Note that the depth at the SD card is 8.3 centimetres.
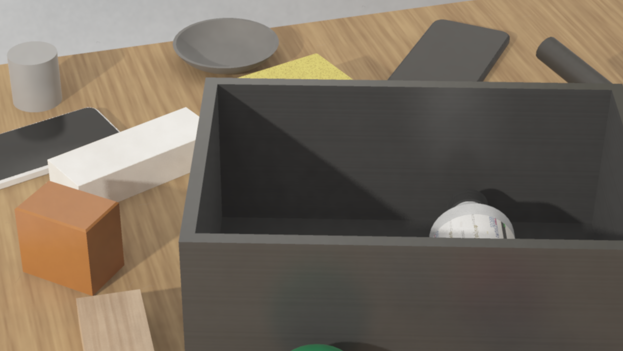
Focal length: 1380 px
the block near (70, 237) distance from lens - 95.6 centimetres
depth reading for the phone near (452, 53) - 126.3 centimetres
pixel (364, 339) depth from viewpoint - 87.2 centimetres
